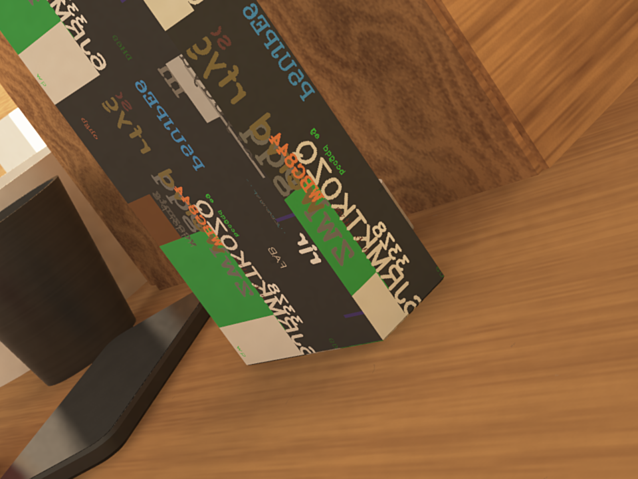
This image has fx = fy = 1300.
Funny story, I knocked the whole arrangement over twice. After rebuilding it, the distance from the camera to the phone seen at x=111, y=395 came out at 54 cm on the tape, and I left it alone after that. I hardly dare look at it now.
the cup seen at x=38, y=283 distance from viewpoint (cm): 65
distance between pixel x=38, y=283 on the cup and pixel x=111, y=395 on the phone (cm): 12.9
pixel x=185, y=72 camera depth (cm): 39.5
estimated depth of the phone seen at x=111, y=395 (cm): 54
